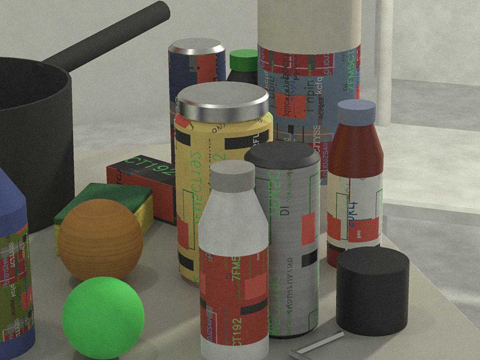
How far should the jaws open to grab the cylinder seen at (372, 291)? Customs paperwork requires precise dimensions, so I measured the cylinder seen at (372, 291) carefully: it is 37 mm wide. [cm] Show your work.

Physical size ≈ 3.7 cm, as given
There's nothing to calculate: the width is 3.7 cm.
